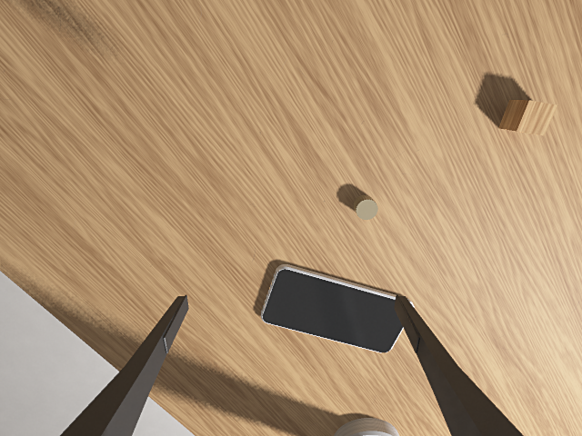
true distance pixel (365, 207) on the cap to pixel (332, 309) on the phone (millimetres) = 120
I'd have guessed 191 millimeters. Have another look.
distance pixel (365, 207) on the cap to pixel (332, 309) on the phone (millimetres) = 120
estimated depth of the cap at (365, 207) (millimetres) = 287
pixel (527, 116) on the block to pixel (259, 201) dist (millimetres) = 233
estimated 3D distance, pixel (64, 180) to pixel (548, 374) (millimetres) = 579
